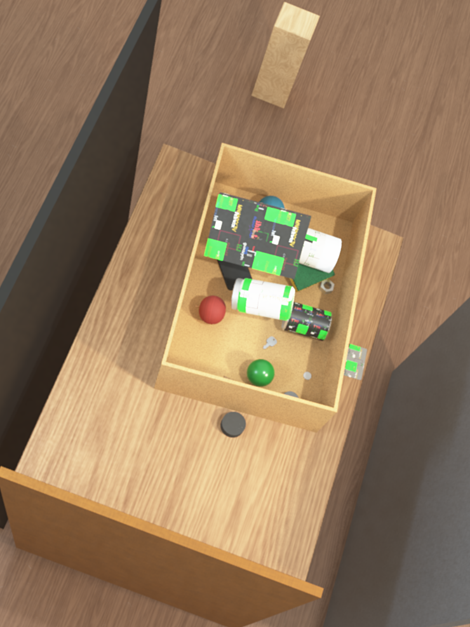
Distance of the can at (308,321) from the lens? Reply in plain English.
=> The distance between the lens and the can at (308,321) is 215 cm.
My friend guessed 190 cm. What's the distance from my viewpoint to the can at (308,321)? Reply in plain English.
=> The z-distance from the camera to the can at (308,321) is 215 cm.
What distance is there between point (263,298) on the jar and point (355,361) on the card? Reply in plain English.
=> Straight-line distance, point (263,298) on the jar to point (355,361) on the card: 31 cm.
